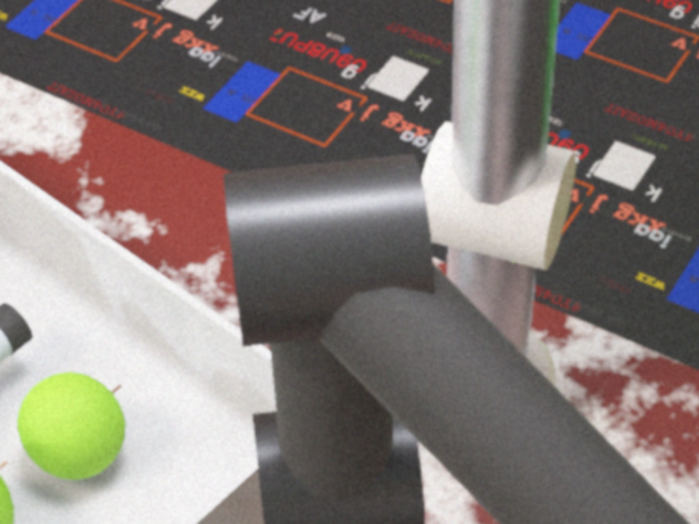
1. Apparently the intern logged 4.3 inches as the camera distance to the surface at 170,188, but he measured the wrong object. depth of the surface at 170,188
45.8 inches.
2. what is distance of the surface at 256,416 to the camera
31.1 inches.
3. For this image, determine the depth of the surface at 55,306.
42.8 inches.
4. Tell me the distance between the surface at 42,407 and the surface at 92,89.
49 inches.
